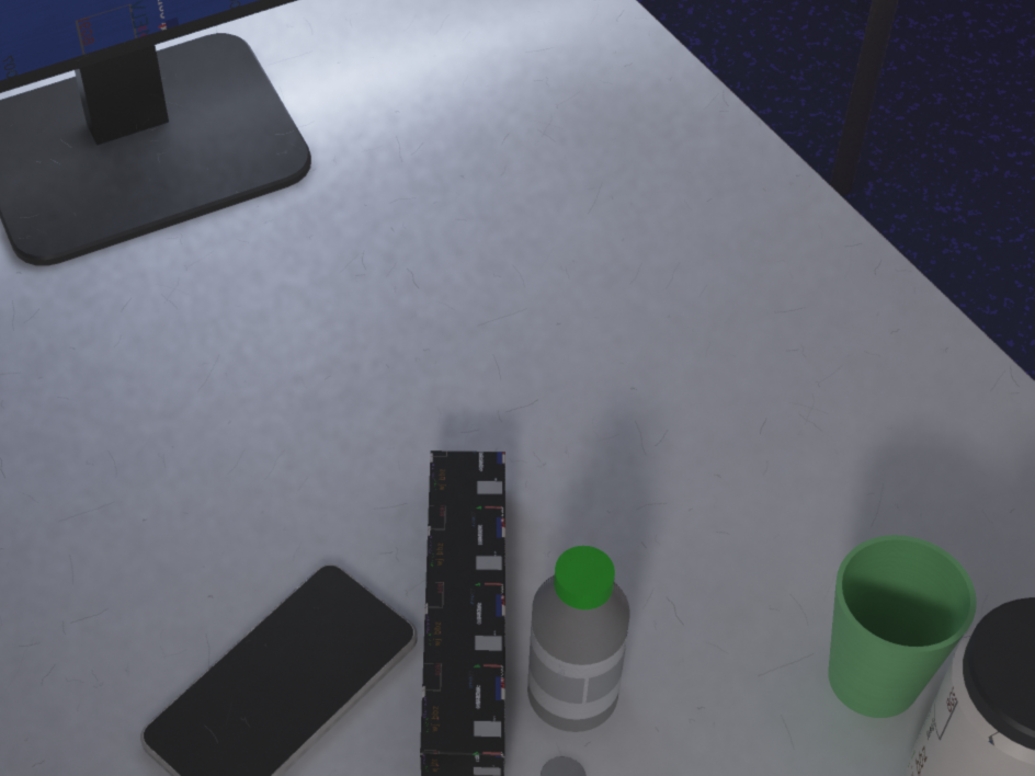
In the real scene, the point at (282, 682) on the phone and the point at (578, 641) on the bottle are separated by 182 mm, point to point.
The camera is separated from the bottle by 896 mm.
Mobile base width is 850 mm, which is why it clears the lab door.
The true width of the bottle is 49 mm.
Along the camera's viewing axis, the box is 970 mm out.
